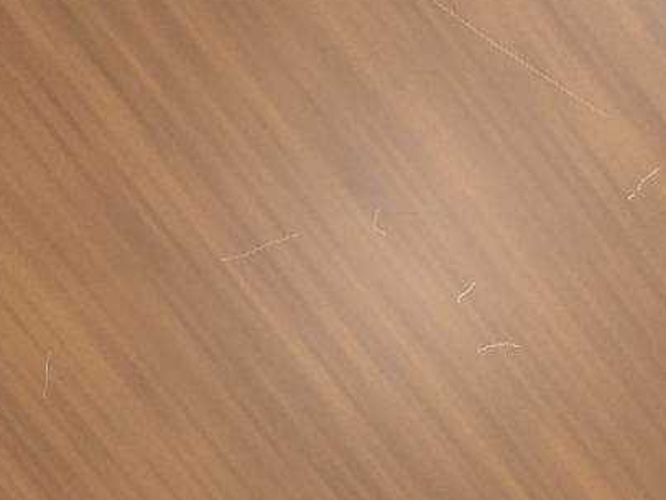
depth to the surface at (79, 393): 15.3 centimetres
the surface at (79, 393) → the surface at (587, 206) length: 9.4 centimetres
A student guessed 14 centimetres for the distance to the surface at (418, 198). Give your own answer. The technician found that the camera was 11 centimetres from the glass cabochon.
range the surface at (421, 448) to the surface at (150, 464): 4.8 centimetres
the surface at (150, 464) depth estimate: 15.4 centimetres
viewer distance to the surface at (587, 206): 14.8 centimetres
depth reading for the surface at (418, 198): 14.9 centimetres
